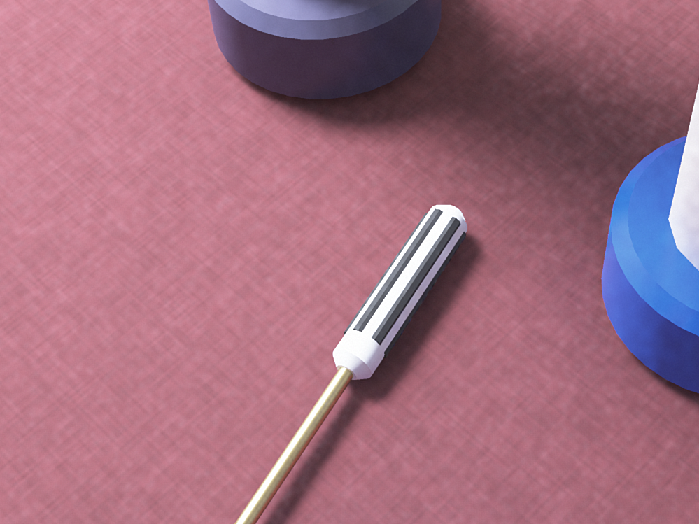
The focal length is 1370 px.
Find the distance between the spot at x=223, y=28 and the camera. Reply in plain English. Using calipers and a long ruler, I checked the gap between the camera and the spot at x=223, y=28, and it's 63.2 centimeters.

The depth is 63.2 centimeters.

